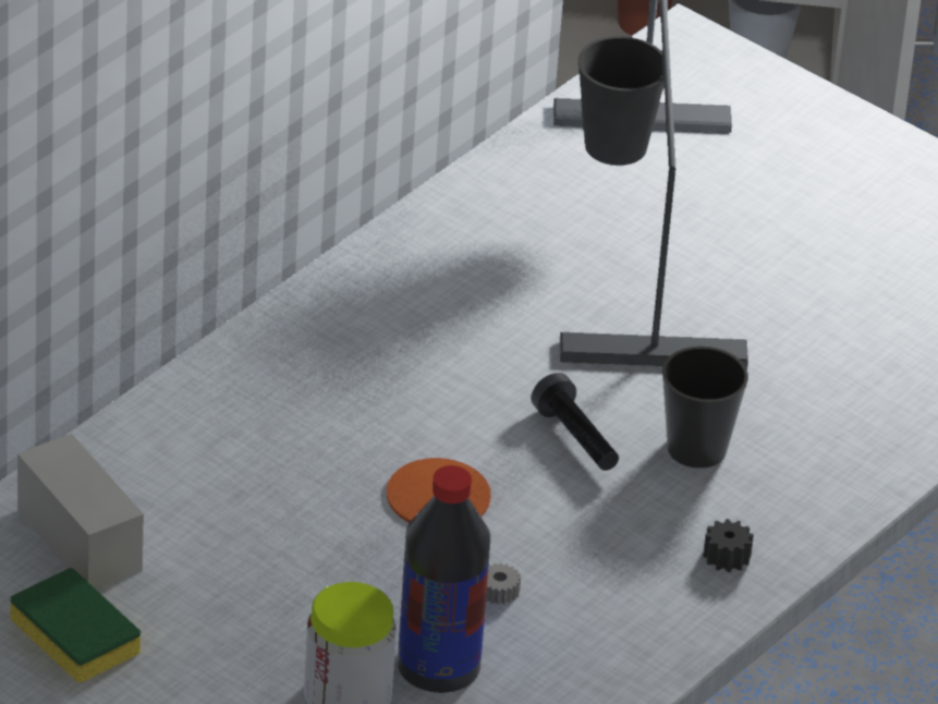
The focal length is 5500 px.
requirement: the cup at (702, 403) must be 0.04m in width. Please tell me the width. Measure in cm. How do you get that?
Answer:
Distance from the camera ≈ 453.5 cm
Endpoints: (665, 407), (739, 407)
Apparent span = 739 − 665 = 74 px
True span = distance from the camera × apparent span ÷ focal length = 453.5 × 74 ÷ 5500 = 6.1 cm
